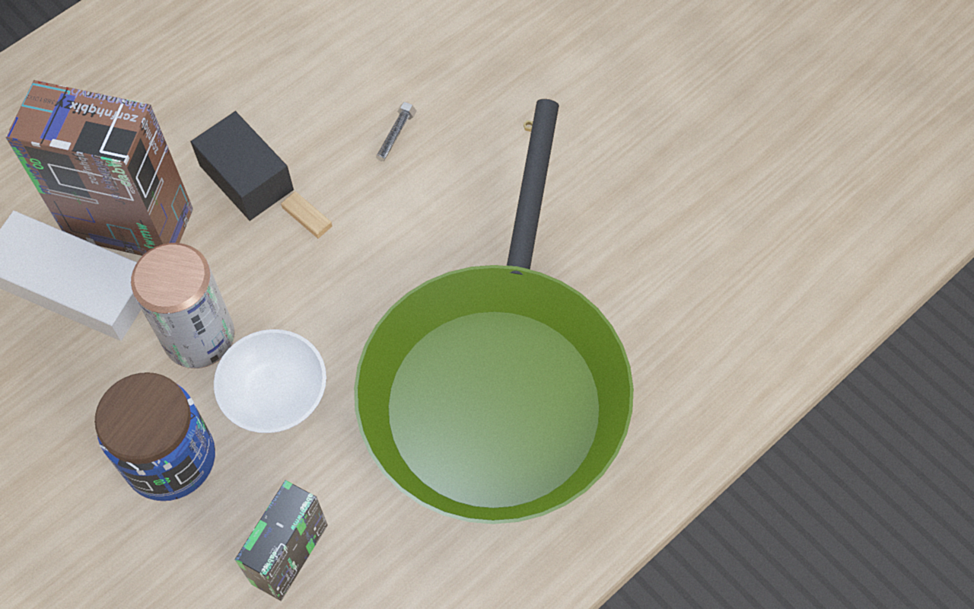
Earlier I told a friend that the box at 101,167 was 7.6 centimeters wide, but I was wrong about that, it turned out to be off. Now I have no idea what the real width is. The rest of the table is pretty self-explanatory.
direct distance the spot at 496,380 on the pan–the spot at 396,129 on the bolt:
28.1 centimeters
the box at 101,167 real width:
16 centimeters
